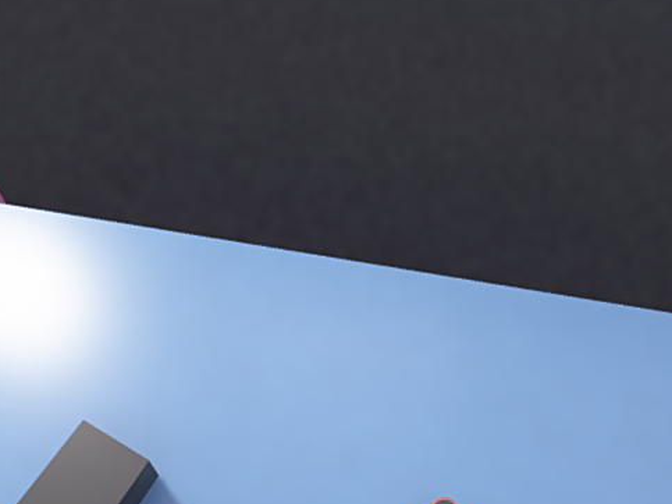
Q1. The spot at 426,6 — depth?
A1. approximately 60.2cm

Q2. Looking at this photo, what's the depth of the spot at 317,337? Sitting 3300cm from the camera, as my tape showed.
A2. 3300cm can't be right. It looks like about 44.9cm.

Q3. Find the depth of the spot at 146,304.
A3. approximately 45.3cm

